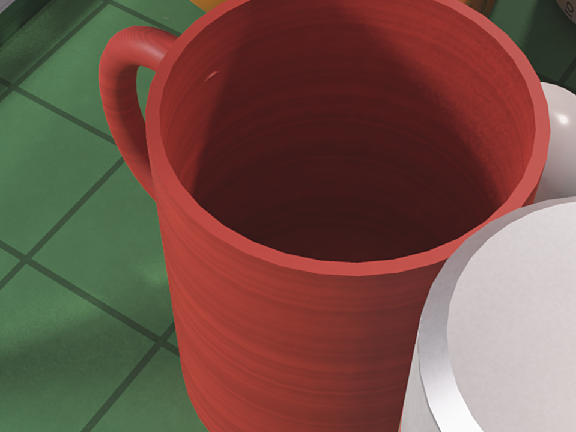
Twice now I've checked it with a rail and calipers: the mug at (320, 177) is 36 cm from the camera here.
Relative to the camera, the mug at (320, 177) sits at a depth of 36 cm.
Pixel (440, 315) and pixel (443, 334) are 0.5 cm apart.
